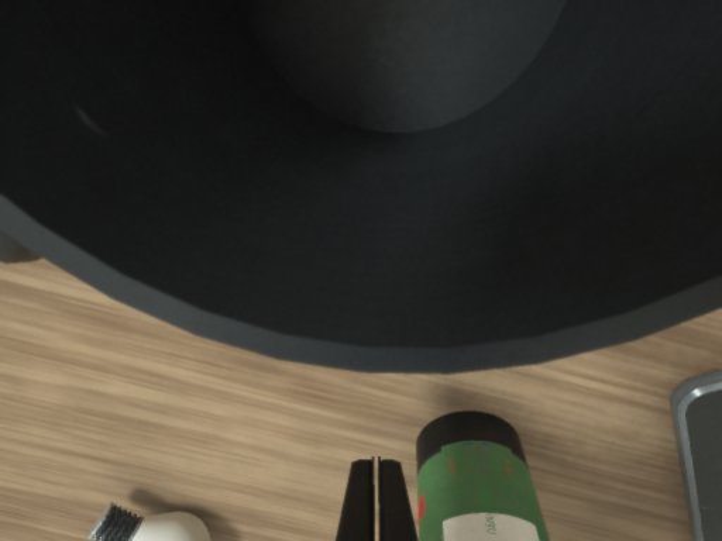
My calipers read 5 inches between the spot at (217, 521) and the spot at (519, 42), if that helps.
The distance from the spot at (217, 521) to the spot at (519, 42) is 5 inches.
